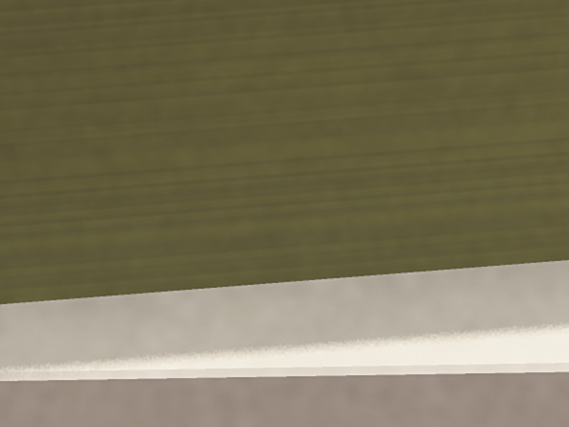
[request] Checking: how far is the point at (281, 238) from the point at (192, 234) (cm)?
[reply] 2.9 centimetres
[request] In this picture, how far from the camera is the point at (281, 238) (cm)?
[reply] 68.2 centimetres
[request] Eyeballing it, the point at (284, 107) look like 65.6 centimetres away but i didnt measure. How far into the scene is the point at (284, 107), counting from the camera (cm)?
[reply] 66.5 centimetres
